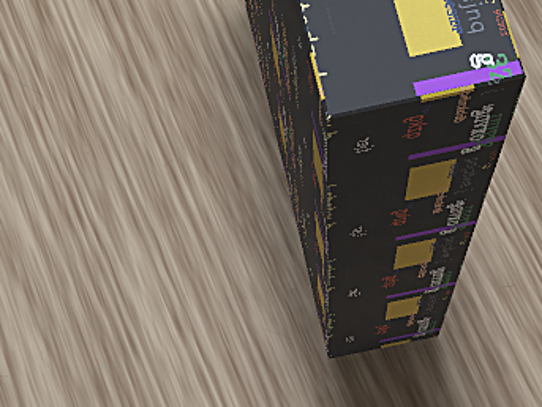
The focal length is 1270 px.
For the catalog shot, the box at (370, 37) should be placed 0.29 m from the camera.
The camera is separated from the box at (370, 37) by 0.34 m.
